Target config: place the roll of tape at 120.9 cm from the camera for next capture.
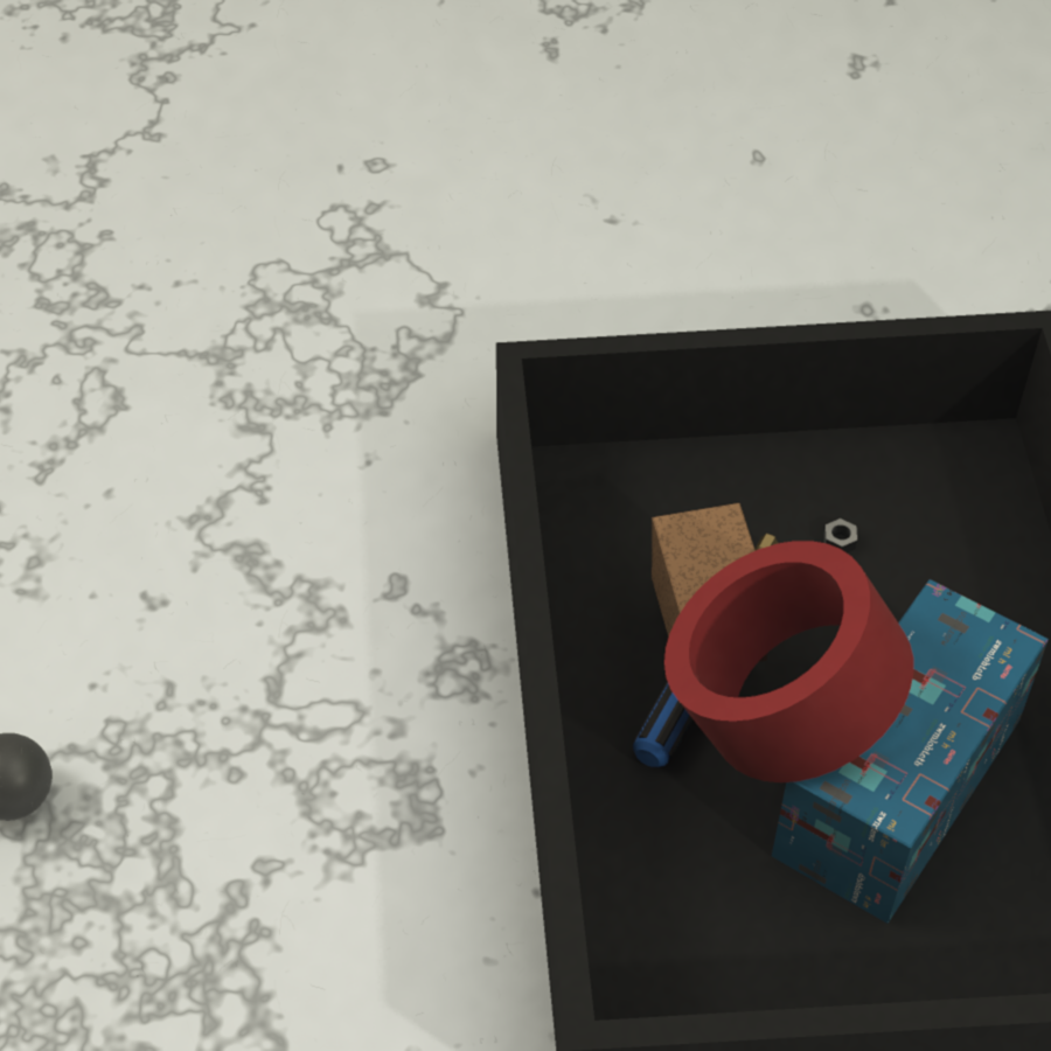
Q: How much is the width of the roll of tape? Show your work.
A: Depth ≈ 91.7 cm
Endpoints: (701, 727), (880, 597)
Size in the image = √((880 - 701)² + (727 - 597)²) = 221 px
Focal length ≈ 2090 px
Real size = depth · size in the image / focal length = 91.7 · 221 / 2090 = 9.7 cm
